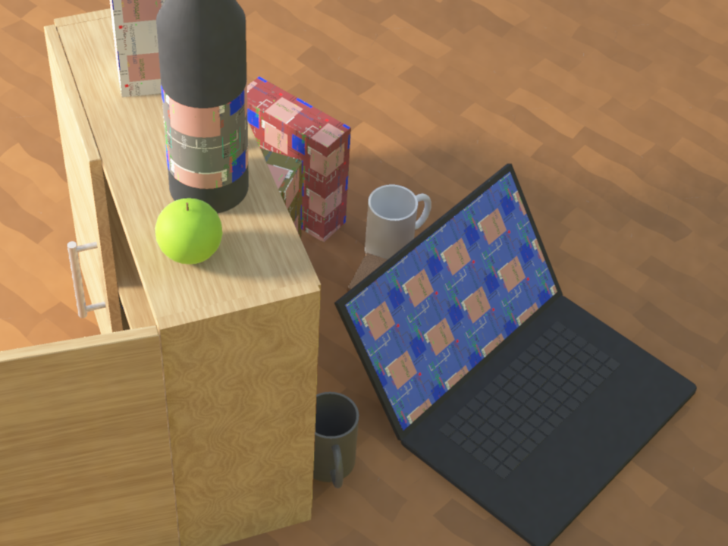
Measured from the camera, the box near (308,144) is 201 cm away.
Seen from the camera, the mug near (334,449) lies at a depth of 179 cm.
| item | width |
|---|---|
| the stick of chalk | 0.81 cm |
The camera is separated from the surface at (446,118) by 233 cm.
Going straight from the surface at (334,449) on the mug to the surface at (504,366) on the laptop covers 32 cm.
